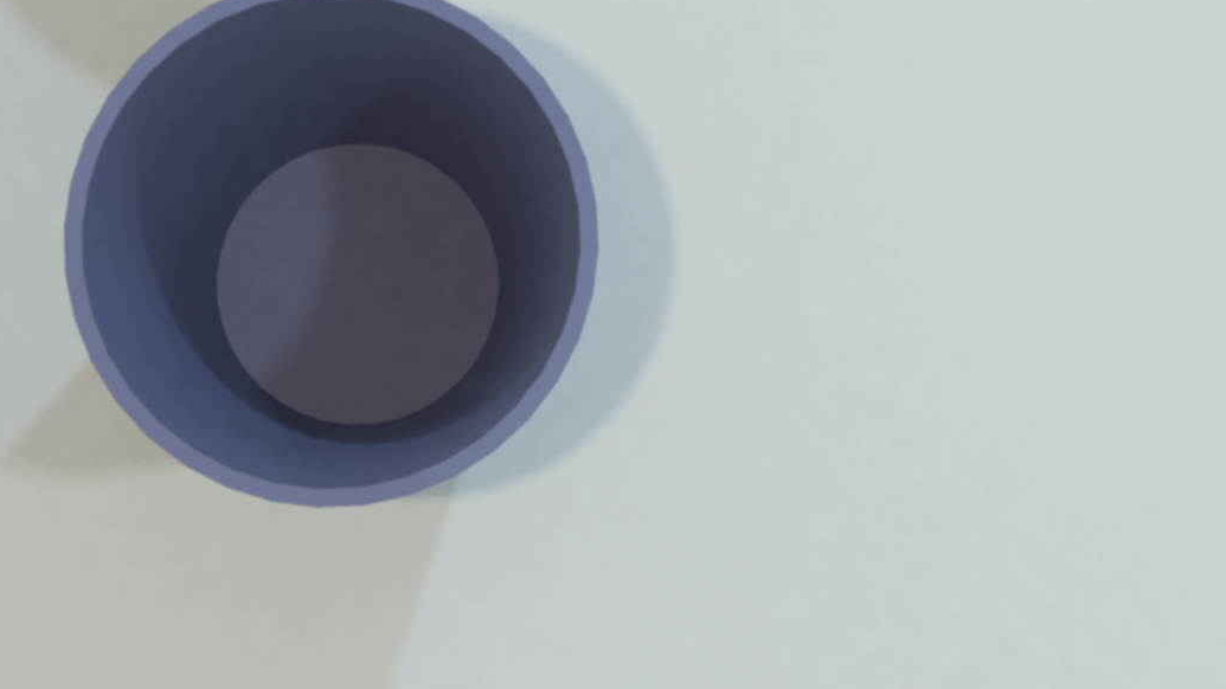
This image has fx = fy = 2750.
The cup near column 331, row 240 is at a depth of 544 millimetres.
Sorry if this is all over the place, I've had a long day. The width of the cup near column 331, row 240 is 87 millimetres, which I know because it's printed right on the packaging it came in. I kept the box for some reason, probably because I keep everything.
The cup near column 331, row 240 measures 87 millimetres across.
